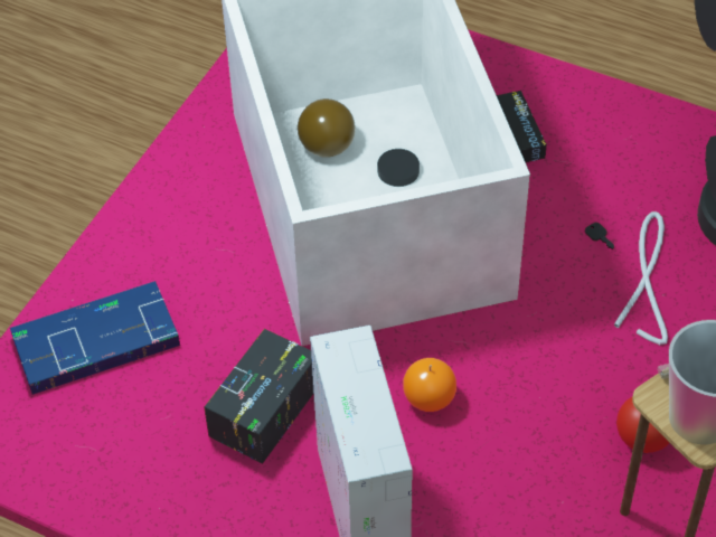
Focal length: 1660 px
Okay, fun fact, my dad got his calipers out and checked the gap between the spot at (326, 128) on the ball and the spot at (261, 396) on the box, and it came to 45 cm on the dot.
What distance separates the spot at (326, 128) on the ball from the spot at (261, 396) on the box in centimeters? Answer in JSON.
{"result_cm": 45}
